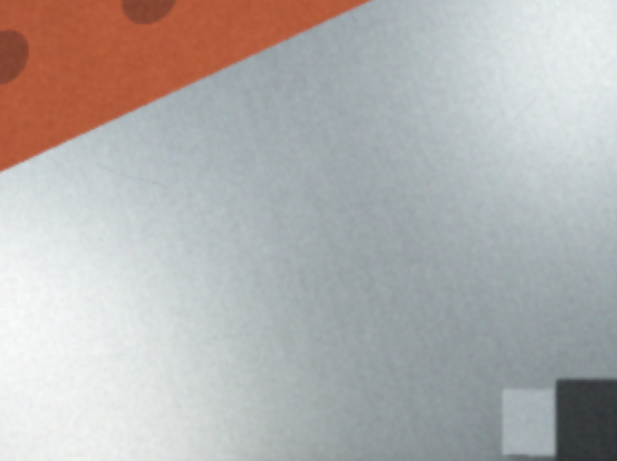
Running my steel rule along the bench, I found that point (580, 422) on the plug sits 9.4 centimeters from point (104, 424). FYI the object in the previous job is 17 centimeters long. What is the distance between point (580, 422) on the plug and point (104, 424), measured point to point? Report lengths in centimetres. 9.4 centimeters.
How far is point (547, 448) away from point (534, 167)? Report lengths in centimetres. Approximately 5.3 centimeters.
